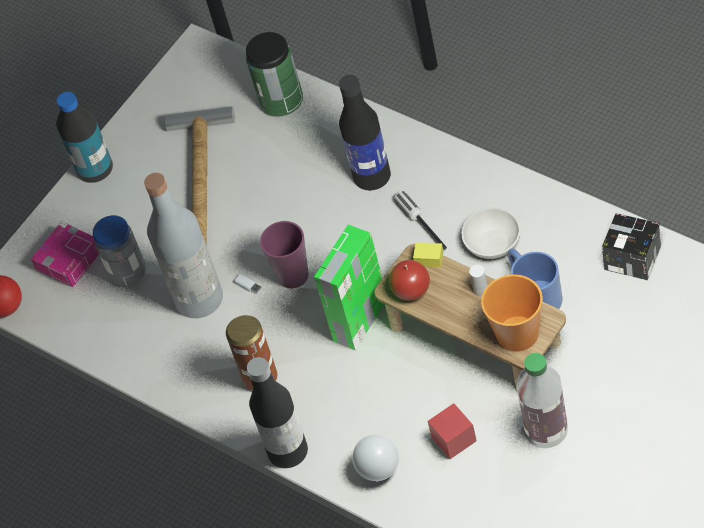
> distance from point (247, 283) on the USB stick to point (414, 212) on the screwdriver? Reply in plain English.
Between point (247, 283) on the USB stick and point (414, 212) on the screwdriver, the distance is 0.28 metres.
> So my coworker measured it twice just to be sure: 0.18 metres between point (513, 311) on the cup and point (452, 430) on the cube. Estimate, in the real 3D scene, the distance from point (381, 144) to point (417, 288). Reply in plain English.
The vector from point (381, 144) to point (417, 288) has a length of 0.28 metres.
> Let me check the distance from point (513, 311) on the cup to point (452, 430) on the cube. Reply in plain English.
The Euclidean distance from point (513, 311) on the cup to point (452, 430) on the cube measures 0.18 metres.
